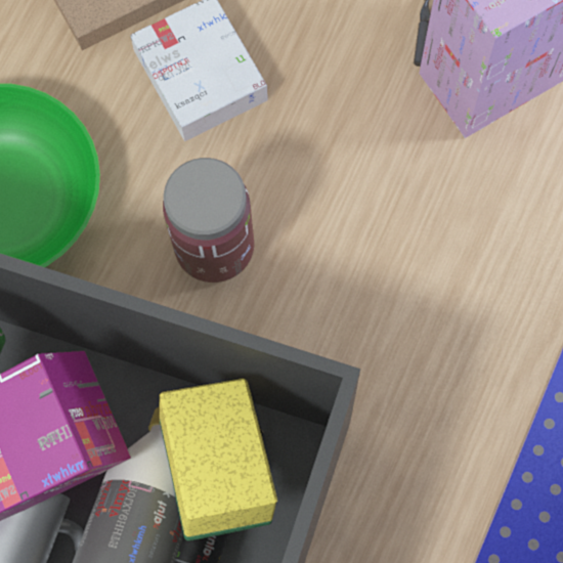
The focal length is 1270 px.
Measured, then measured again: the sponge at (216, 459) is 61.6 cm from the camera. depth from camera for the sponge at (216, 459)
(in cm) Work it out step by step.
Depth: about 61.6 cm (from the question)
There's nothing to calculate: the depth is 61.6 cm.
